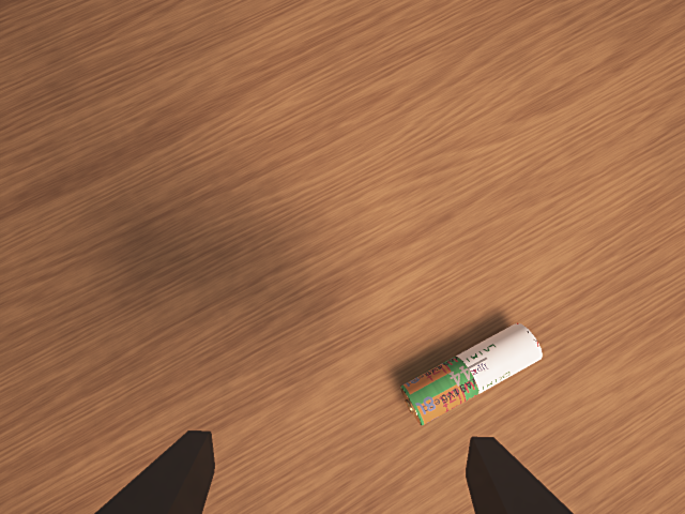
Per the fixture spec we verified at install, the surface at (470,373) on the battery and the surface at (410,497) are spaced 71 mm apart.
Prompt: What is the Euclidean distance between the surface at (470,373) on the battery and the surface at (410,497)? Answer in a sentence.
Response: The vector from the surface at (470,373) on the battery to the surface at (410,497) has a length of 71 mm.

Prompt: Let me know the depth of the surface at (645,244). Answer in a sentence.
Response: The z-distance from the camera to the surface at (645,244) is 244 mm.

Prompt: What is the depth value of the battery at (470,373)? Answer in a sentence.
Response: The z-distance from the camera to the battery at (470,373) is 206 mm.

